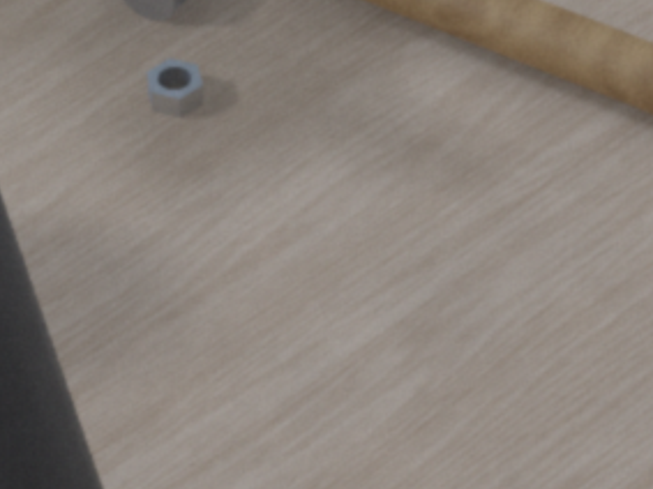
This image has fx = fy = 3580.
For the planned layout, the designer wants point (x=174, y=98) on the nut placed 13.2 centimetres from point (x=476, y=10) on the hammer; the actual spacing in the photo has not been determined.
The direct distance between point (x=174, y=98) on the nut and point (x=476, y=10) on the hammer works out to 11.8 centimetres.
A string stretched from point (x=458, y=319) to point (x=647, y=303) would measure 6.7 centimetres.
